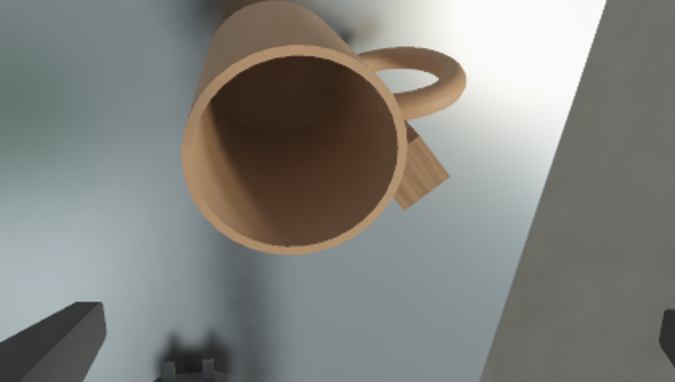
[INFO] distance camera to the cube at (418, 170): 10.6 inches
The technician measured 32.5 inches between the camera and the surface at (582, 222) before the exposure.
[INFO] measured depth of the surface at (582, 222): 32.5 inches
